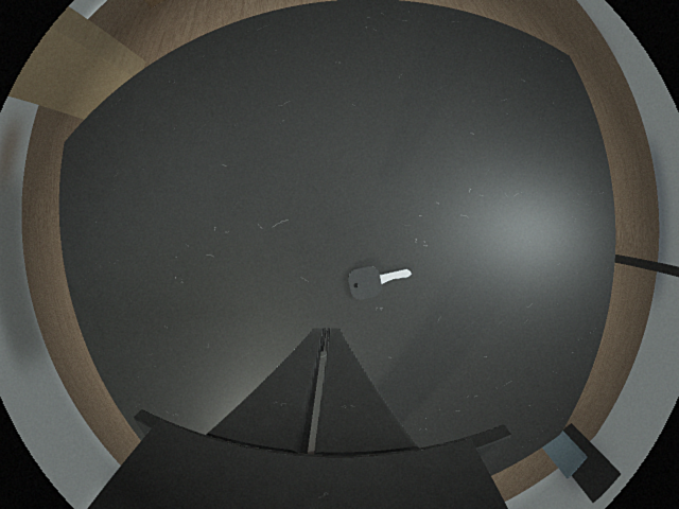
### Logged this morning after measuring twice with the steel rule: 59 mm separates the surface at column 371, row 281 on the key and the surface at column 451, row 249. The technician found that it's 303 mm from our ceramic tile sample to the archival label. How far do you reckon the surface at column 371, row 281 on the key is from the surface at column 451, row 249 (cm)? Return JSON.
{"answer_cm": 5.9}

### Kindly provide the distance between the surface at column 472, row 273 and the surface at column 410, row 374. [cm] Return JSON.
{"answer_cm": 9}

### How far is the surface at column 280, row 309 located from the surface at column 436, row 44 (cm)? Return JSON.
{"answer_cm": 24.6}

